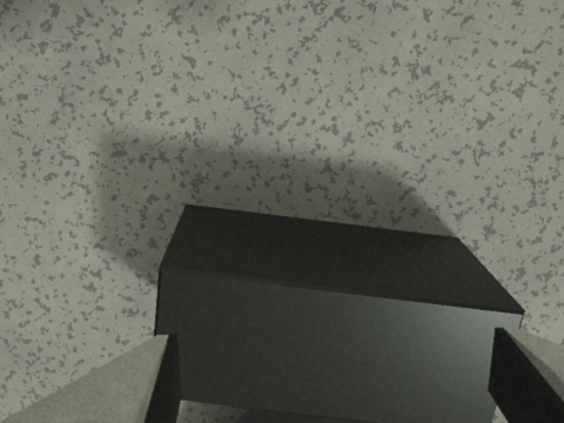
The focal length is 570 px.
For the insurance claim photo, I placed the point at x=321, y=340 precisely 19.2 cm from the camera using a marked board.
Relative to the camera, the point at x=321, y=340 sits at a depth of 19.2 cm.
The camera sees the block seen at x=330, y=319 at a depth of 19 cm.
